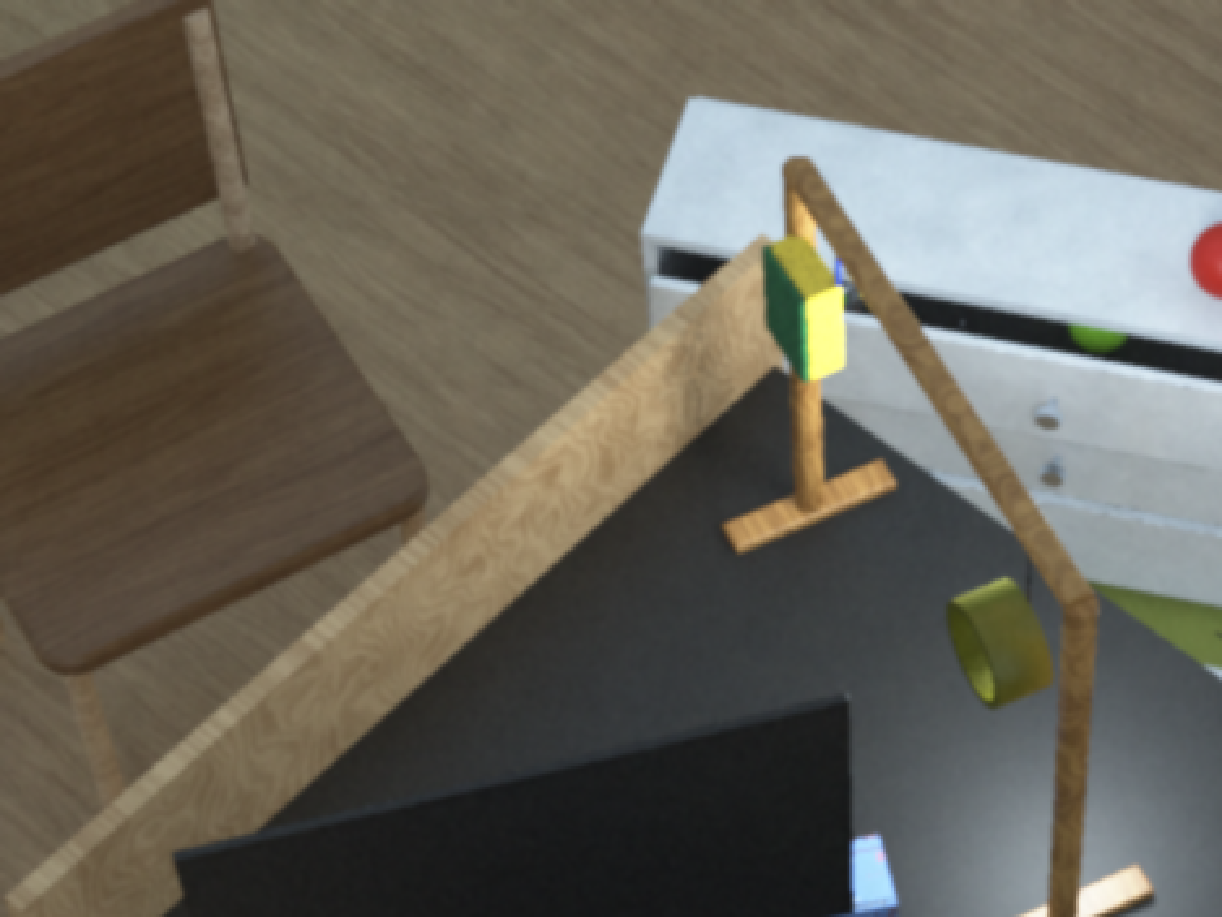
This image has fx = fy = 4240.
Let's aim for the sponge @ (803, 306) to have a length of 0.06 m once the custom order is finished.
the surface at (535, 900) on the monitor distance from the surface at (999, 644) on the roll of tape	0.41 m
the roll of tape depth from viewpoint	3.29 m
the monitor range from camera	3.28 m
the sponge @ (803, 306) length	0.12 m
